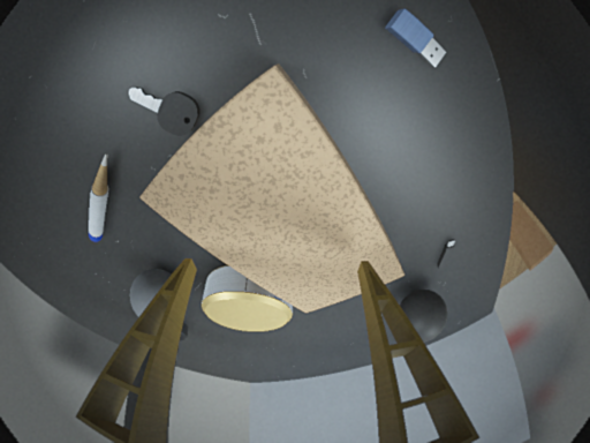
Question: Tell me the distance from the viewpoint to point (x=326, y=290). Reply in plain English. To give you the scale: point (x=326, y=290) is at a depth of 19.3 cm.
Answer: The stated value is 19.3 cm.

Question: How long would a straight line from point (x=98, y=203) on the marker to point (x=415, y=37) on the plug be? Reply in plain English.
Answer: 27.1 cm

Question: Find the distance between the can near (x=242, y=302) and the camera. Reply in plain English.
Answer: The camera is 20.1 cm from the can near (x=242, y=302).

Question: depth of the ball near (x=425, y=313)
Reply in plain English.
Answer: 24 cm.

